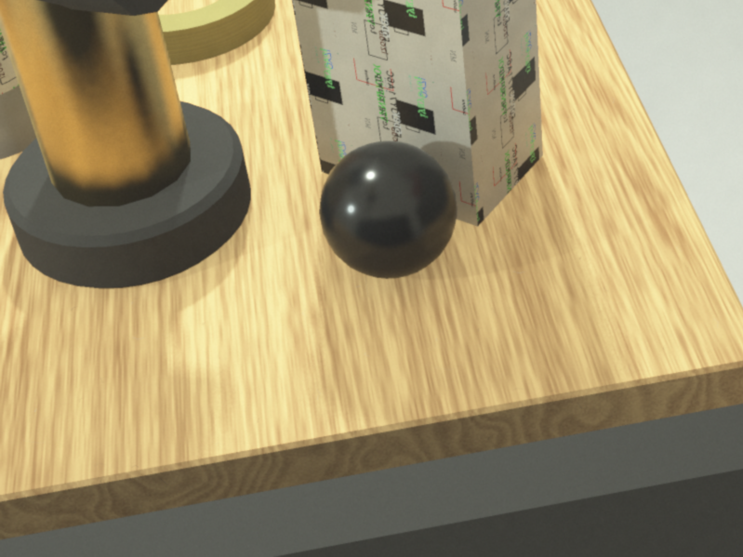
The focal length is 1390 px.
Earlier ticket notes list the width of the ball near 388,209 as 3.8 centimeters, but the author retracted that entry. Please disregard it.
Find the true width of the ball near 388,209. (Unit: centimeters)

6.5

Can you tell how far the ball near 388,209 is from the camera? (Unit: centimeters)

64.1

